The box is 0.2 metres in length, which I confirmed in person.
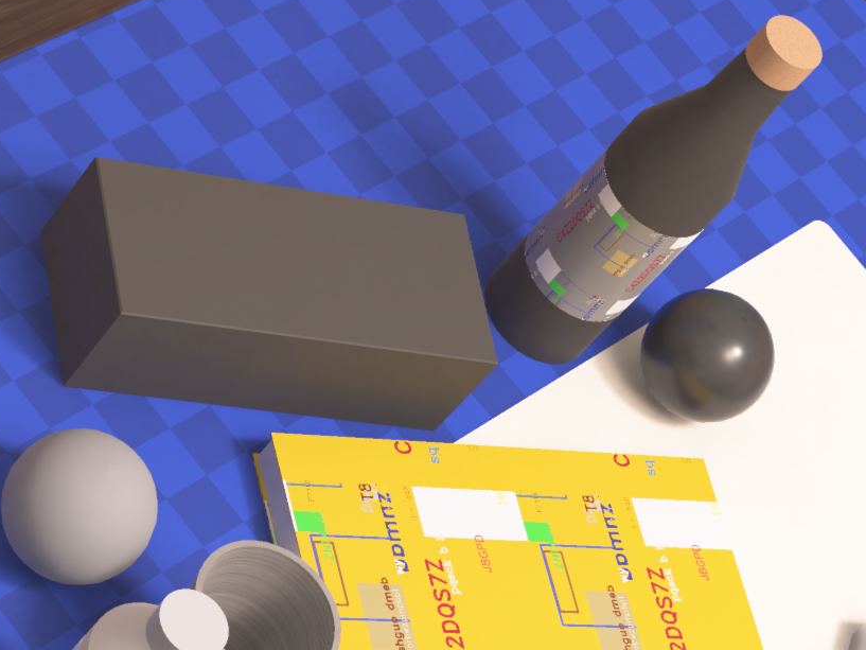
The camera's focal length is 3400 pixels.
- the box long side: 0.2 metres
